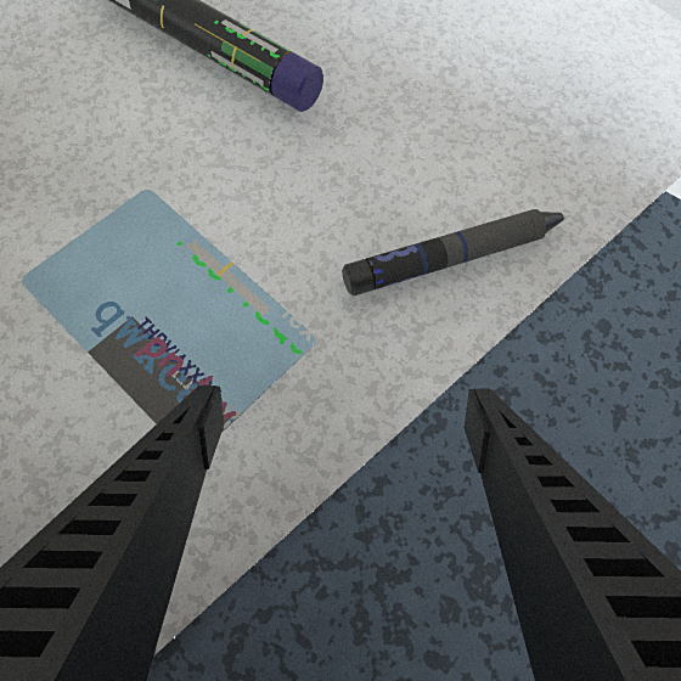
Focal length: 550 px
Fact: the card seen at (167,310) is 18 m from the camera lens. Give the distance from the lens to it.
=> Roughly 18 centimeters. The 18 m figure must have the wrong number or unit.
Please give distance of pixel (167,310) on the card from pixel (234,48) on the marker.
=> 10.6 centimeters.
